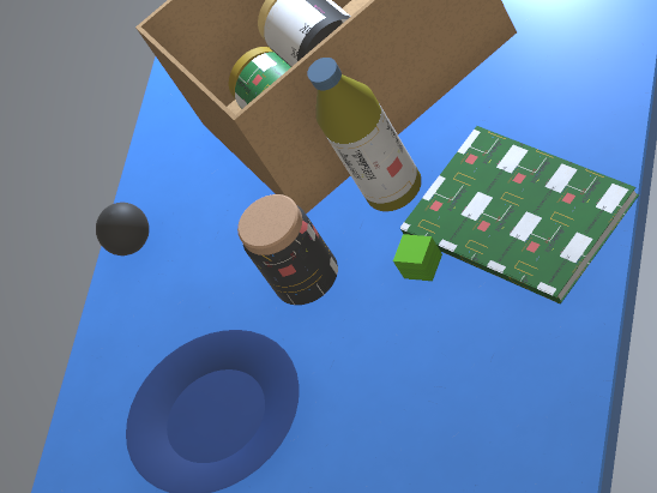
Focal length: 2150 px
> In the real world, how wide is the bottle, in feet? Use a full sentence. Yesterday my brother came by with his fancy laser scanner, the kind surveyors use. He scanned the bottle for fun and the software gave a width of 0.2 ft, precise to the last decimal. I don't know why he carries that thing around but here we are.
The bottle has a width of 0.2 ft.
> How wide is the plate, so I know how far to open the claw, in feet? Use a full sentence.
Measured across, the plate comes to 0.6 ft.
